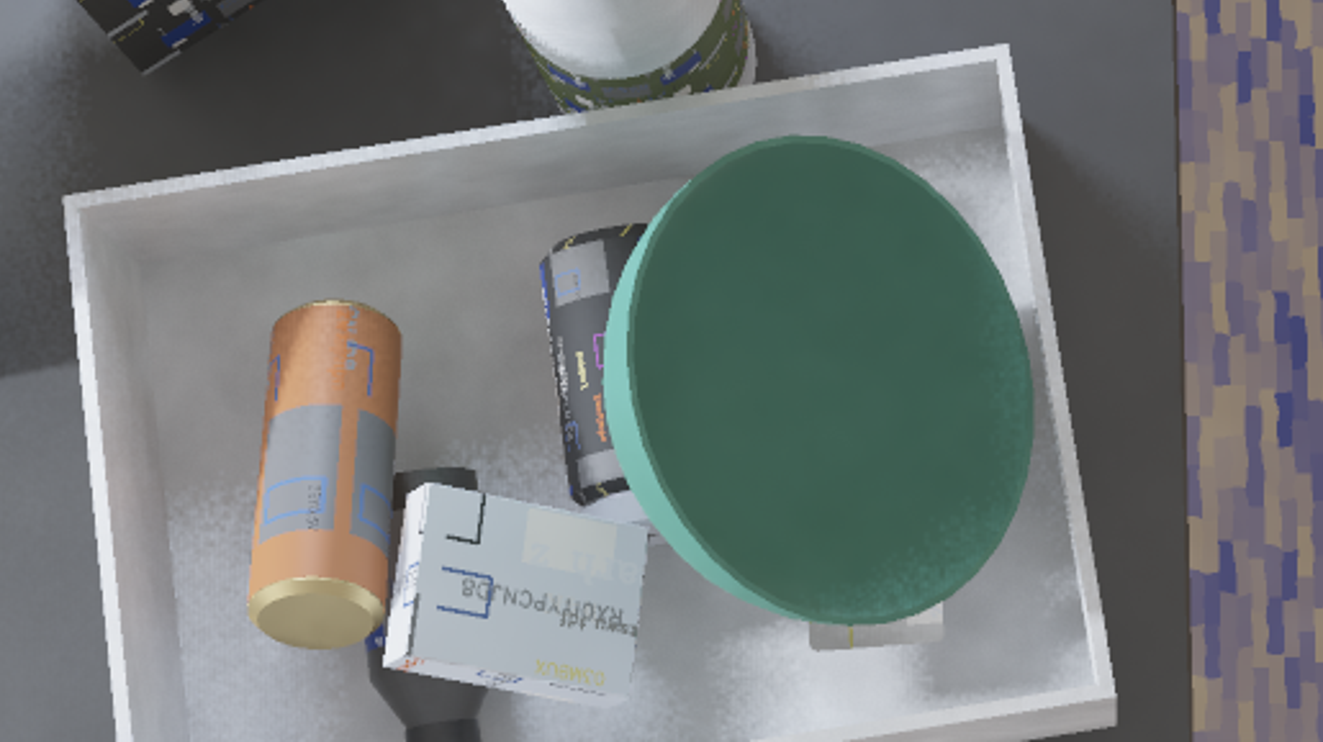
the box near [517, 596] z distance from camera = 1.73 m
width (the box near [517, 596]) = 0.1 m
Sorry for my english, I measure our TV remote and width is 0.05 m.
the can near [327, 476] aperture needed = 0.05 m
